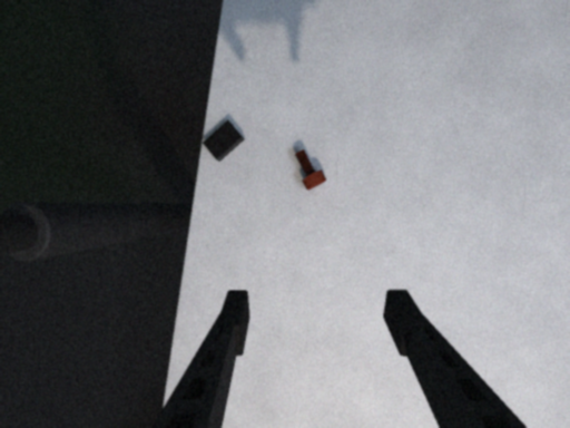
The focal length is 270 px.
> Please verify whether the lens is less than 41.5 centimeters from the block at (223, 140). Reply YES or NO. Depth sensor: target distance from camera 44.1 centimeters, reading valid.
NO
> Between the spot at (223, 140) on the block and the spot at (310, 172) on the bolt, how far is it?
15 centimeters
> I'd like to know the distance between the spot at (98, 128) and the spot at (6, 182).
56.3 centimeters
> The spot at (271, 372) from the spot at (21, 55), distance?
182.8 centimeters
